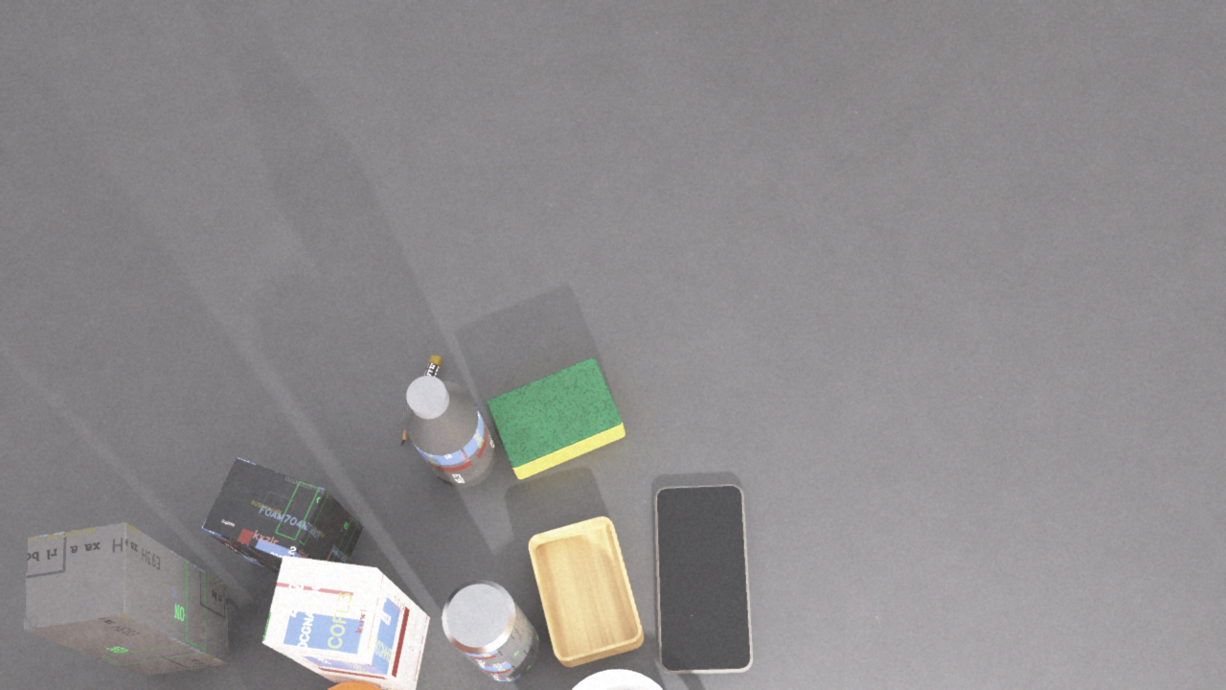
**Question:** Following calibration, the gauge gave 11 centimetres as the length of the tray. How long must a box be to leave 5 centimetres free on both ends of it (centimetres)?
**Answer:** 21 centimetres

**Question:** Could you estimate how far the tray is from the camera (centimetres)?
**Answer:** about 106.5 centimetres

